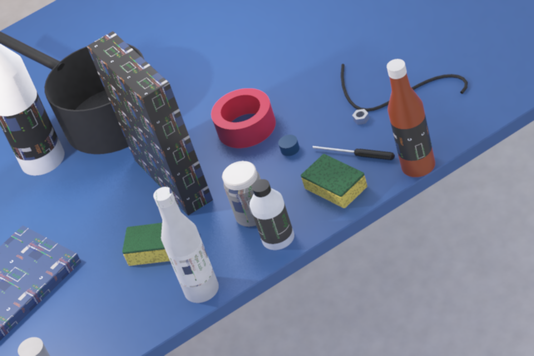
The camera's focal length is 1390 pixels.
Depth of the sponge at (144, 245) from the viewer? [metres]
2.4
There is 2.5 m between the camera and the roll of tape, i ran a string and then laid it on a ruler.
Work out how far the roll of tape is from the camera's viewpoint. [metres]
2.5
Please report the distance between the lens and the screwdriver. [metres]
2.4
